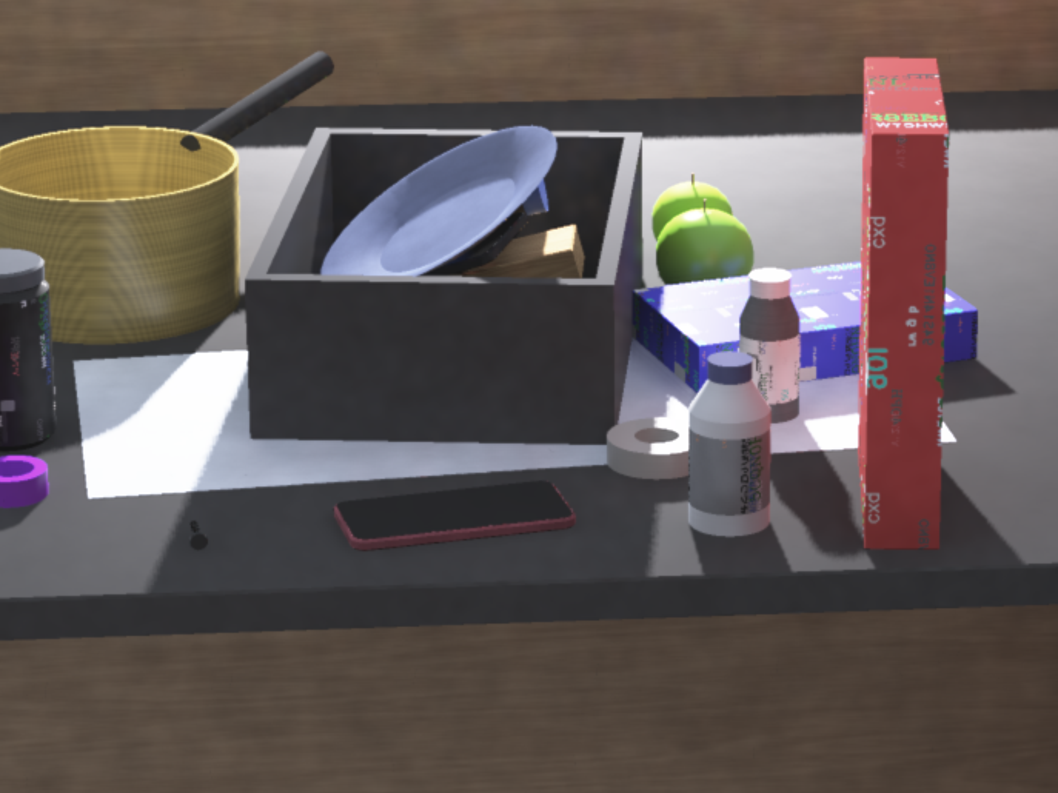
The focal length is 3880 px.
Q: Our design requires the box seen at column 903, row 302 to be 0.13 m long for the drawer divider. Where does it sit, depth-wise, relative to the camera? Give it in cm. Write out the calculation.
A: Physical size ~ 33.3 cm
Endpoints: (898, 549), (907, 59)
Size in pixels = sqrt((907 - 898)**2 + (549 - 59)**2) = 490 px
Distance from the camera = focal length * physical size / size in pixels = 3880 * 33.3 / 490 = 263.7 cm
